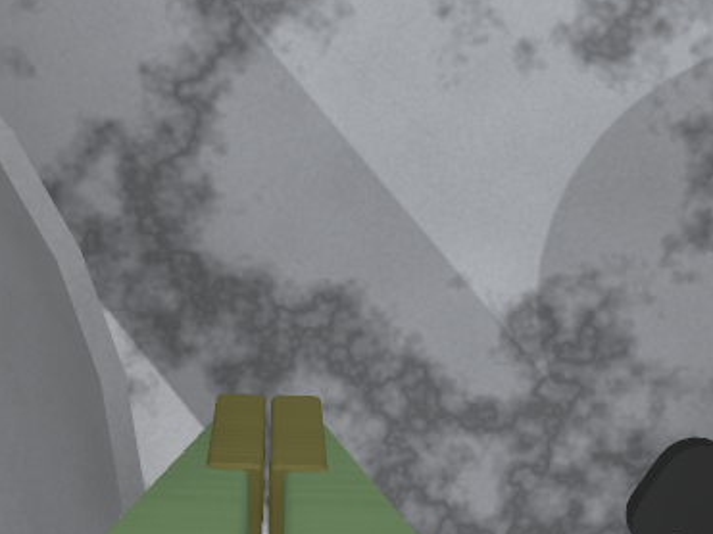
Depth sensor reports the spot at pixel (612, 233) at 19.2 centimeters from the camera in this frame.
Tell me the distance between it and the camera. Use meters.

0.192

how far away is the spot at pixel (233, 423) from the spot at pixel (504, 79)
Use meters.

0.075

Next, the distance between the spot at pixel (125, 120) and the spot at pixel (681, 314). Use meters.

0.105

